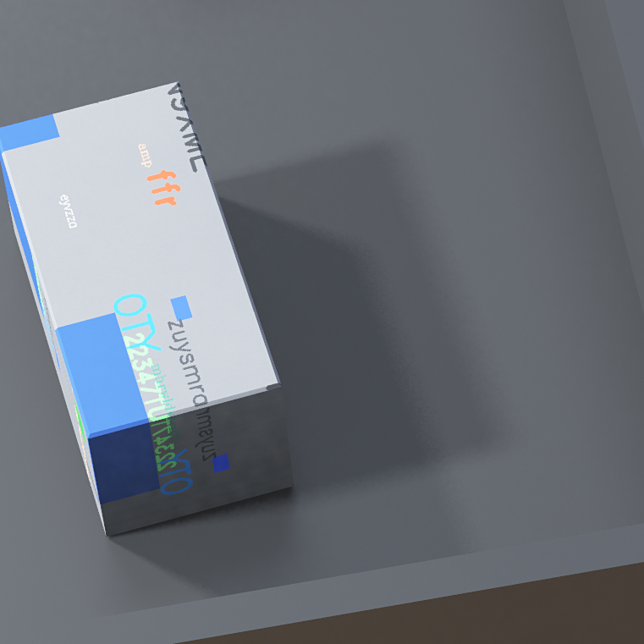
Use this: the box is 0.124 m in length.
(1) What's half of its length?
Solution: 0.062 m.
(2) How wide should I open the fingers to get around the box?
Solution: 0.059 m.
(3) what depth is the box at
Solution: 1.19 m.
